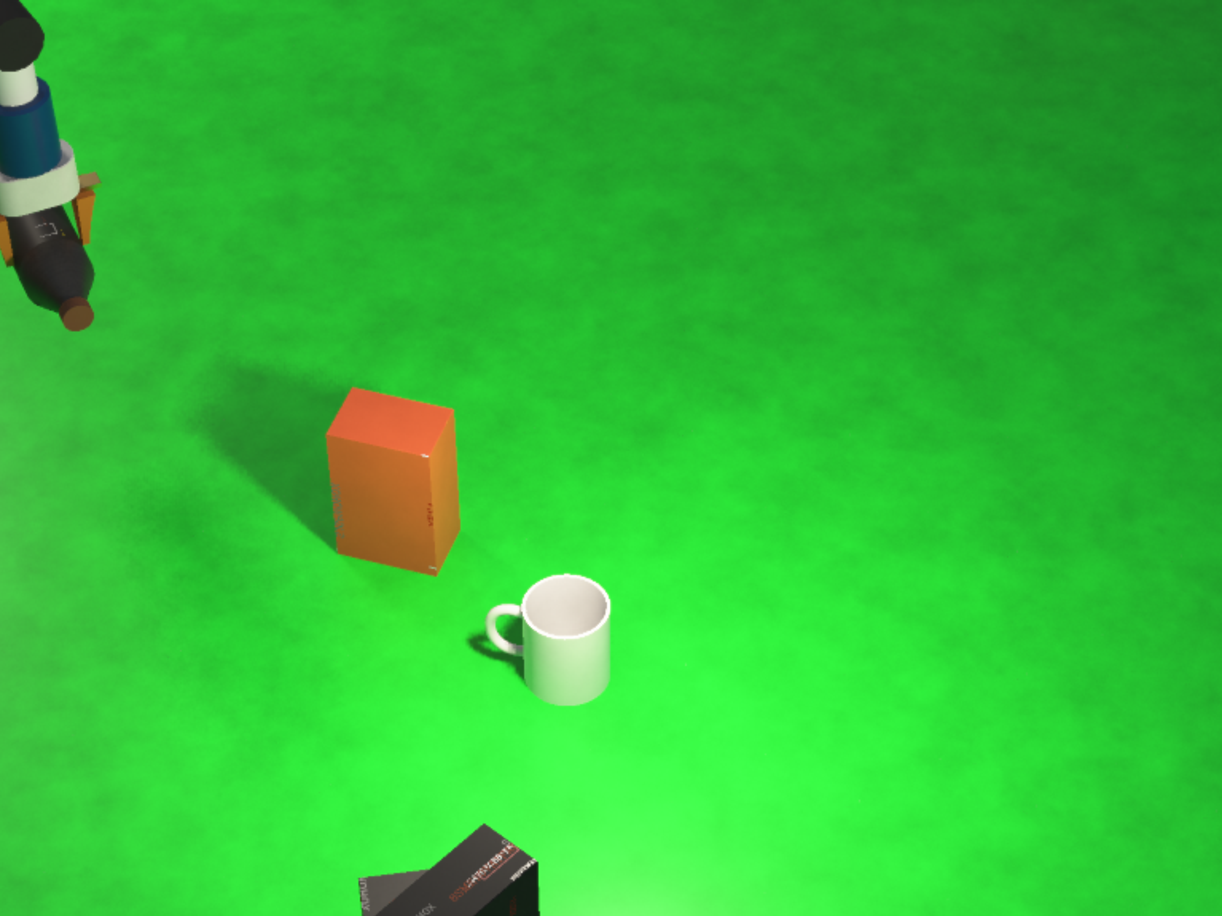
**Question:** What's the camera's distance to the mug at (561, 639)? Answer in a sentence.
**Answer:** I'd say 8.6 ft.

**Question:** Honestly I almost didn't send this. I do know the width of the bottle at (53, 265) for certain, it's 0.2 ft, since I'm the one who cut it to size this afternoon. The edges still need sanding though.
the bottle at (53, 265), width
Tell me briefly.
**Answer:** 0.2 ft

